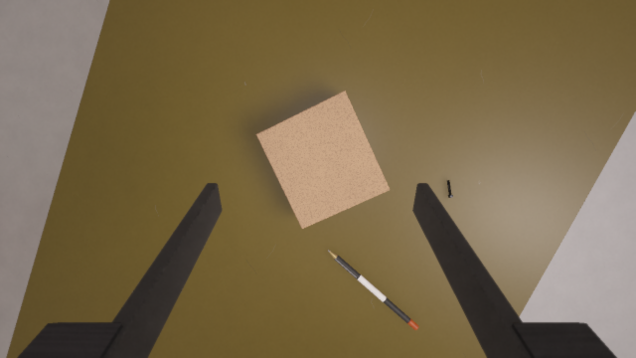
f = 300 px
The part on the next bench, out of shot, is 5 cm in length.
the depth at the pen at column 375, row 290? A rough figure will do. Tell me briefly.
Estimated at 35 cm.
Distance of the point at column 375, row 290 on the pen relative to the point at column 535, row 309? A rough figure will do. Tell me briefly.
Roughly 118 cm in a straight line.
